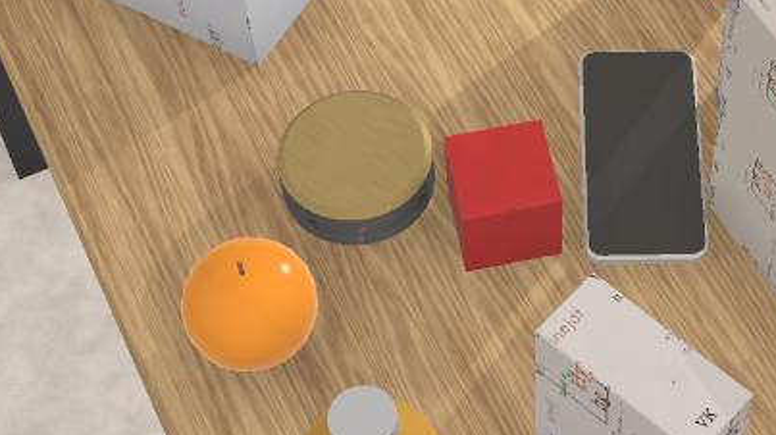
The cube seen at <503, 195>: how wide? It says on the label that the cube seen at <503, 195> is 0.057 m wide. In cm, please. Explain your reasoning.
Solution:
Physical size = 5.7 cm (from the question)
So the width is 5.7 cm.
